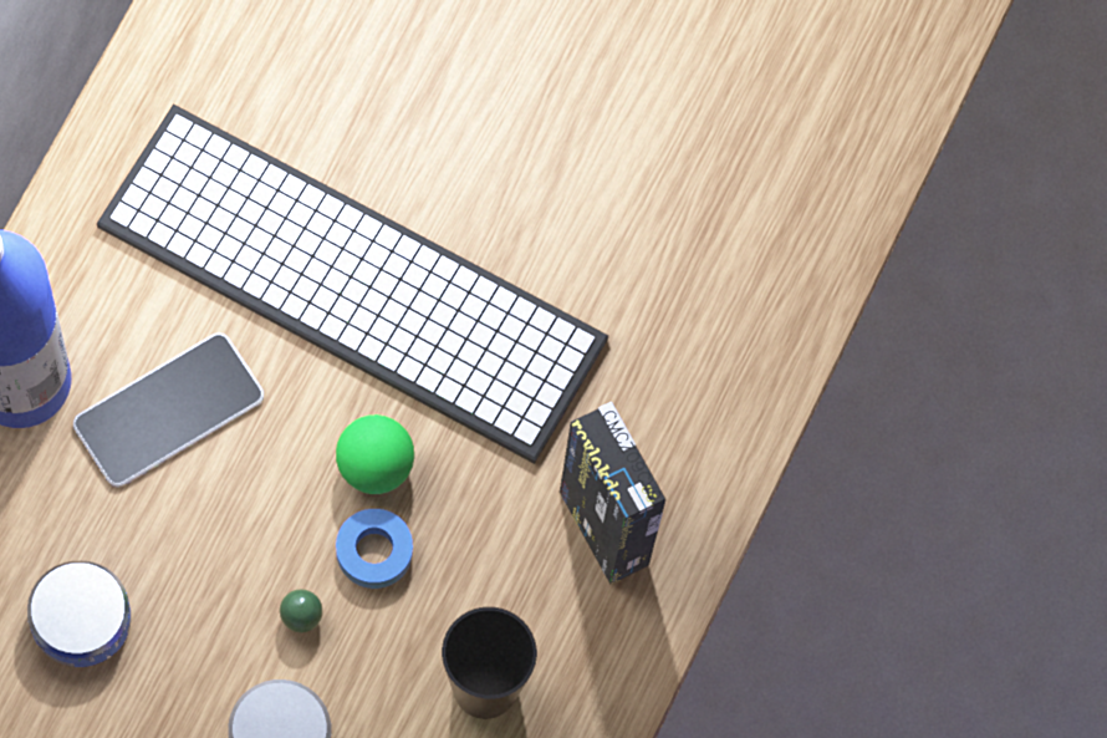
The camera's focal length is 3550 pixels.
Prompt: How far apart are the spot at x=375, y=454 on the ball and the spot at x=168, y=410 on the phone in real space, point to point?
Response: I'd say 0.19 meters.

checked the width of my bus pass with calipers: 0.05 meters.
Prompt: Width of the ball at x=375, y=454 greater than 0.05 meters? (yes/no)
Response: Yes

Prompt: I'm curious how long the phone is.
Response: close to 0.15 meters

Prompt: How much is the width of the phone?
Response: I'd put it at 0.07 meters.

